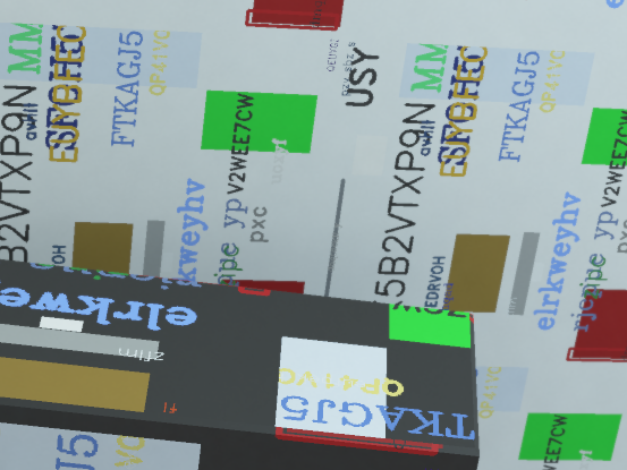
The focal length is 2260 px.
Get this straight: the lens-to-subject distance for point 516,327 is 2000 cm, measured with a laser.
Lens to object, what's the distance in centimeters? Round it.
I think there's been a mix-up: it looks like 39 cm, not 2000 cm.
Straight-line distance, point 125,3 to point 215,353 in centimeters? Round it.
I'd say 5 cm.
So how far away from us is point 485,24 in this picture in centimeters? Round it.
Its depth is about 35 cm.
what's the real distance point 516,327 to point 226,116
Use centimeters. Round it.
The distance is about 7 cm.
